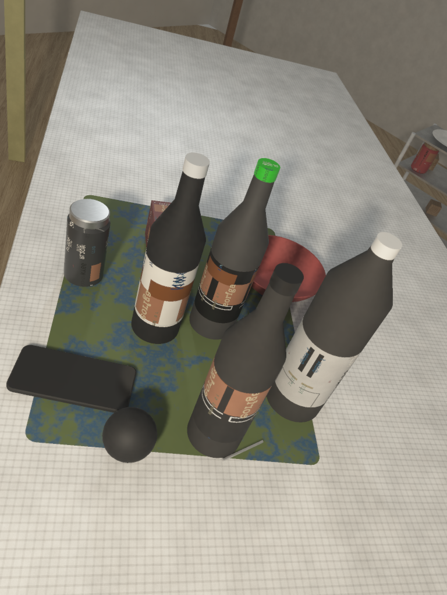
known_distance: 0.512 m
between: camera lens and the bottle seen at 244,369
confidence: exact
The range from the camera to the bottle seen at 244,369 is 0.512 m.
